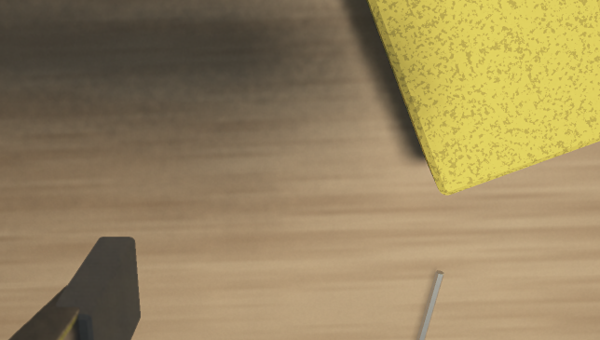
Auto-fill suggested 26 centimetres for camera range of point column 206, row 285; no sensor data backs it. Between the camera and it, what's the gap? 28.3 centimetres
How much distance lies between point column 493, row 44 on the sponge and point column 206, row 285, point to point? 13.8 centimetres
